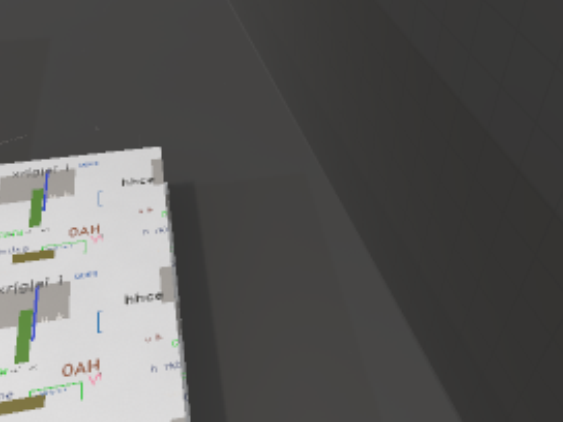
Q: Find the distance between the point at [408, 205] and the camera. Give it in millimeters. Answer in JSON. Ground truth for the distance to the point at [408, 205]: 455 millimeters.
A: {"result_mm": 455}
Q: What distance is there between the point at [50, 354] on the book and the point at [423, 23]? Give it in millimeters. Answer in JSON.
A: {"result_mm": 287}
